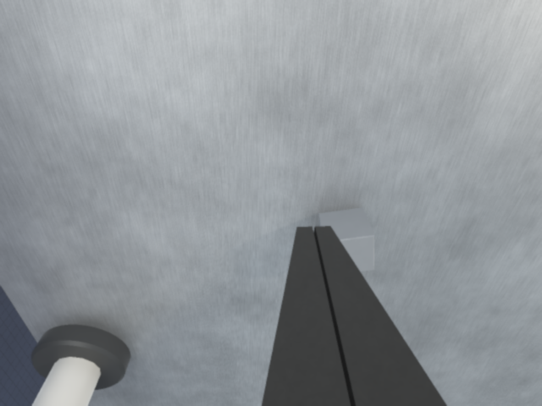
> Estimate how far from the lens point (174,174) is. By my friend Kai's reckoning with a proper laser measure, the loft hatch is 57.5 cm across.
~23 cm
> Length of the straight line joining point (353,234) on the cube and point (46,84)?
~21 cm
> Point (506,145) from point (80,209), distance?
~30.1 cm
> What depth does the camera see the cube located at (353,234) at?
~22.4 cm
